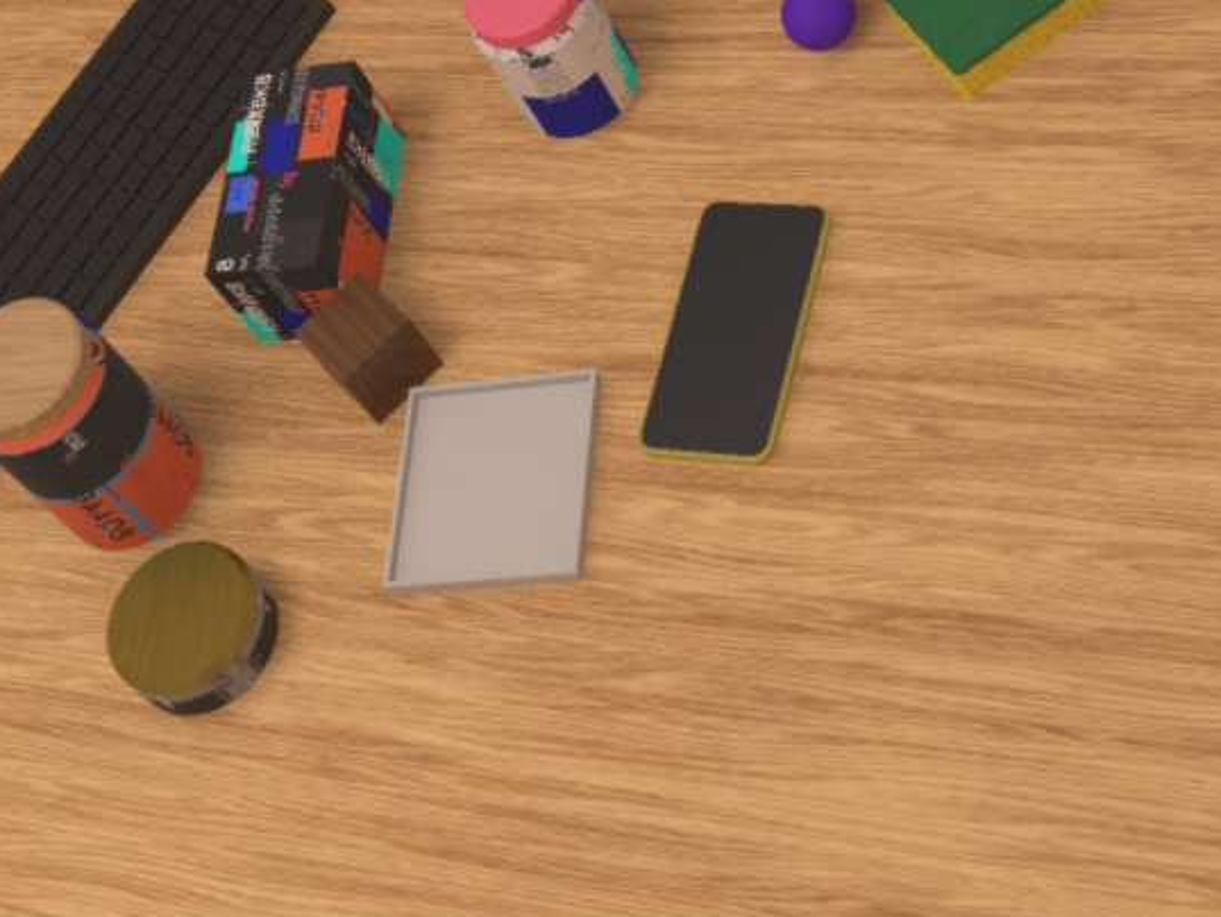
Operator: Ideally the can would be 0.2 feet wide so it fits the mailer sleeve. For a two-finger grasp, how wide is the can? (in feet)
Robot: Approx. 0.3 feet.
